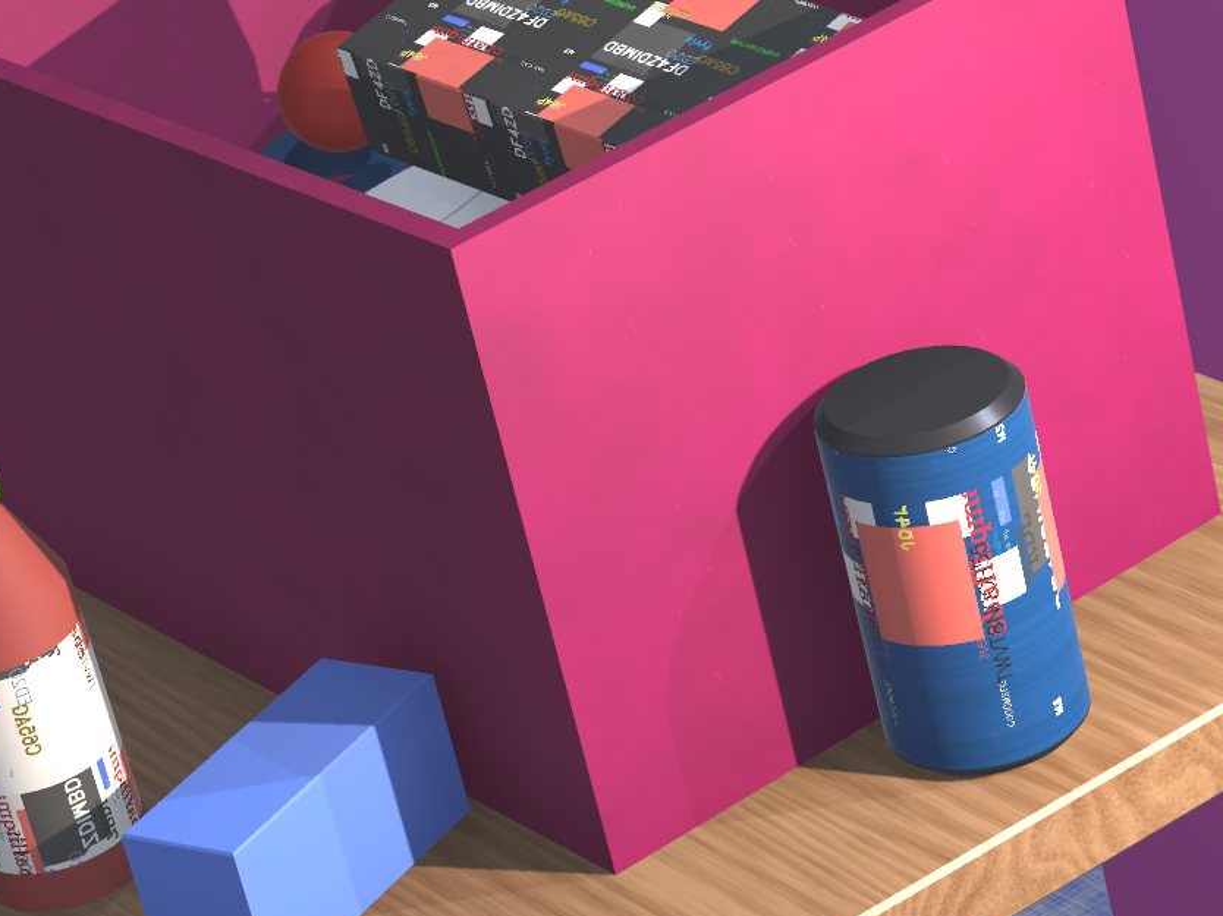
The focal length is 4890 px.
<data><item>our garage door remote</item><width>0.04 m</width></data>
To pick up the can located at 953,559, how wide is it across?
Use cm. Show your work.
Distance from the camera ≈ 150.8 cm
Edges: (849, 583), (1057, 539)
Span in pixels = √((1057 - 849)² + (583 - 539)²) = 213 px
Physical span = distance from the camera · span in pixels / focal length = 150.8 · 213 / 4890 = 6.6 cm
